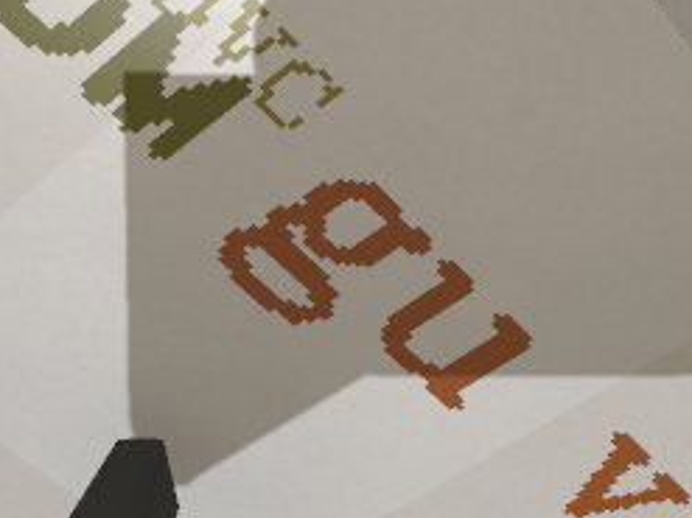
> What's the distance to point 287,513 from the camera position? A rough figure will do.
Close to 12 centimetres.
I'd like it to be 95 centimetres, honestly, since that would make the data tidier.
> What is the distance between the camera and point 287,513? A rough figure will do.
Maybe 12 centimetres.
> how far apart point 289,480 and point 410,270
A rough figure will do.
3 centimetres
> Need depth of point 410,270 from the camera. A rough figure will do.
Around 10 centimetres.
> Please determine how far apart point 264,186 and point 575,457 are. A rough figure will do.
I'd say 4 centimetres.
